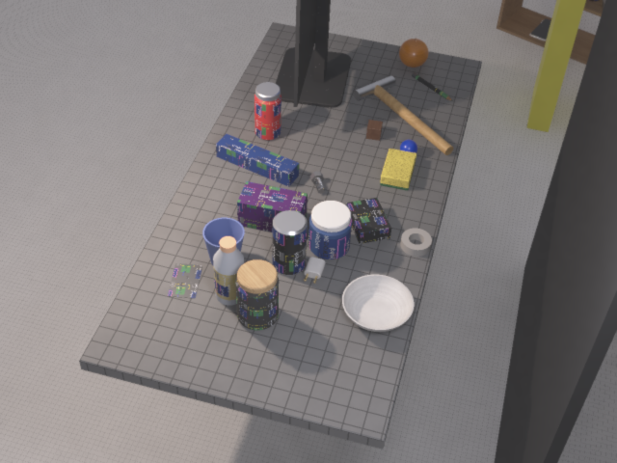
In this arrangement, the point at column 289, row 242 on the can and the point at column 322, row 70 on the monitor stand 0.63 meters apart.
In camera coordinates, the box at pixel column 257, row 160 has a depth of 1.95 meters.
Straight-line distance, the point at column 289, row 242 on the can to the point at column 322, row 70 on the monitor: 0.63 meters.
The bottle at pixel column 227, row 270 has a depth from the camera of 1.65 meters.
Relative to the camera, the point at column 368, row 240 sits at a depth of 1.84 meters.
